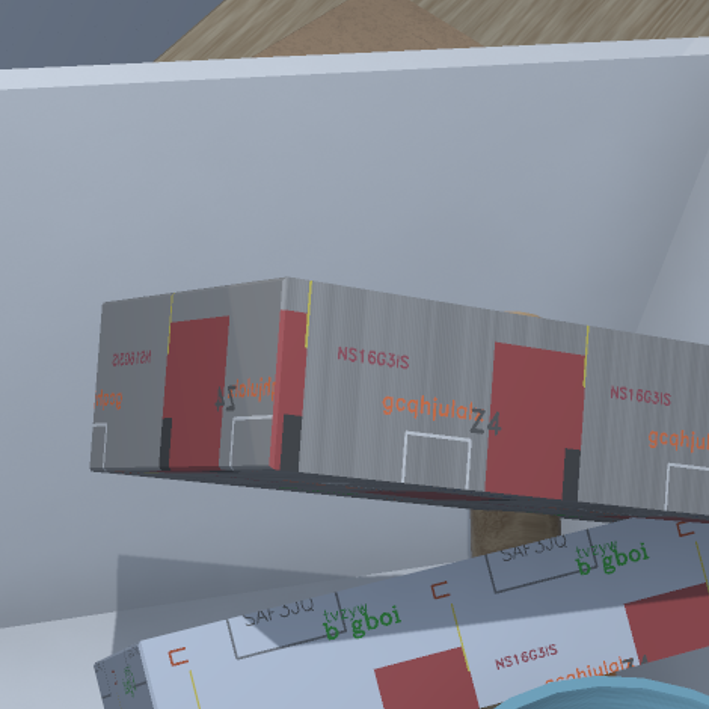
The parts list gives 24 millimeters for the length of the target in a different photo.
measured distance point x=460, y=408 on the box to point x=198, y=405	59 millimeters
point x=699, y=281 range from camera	710 millimeters
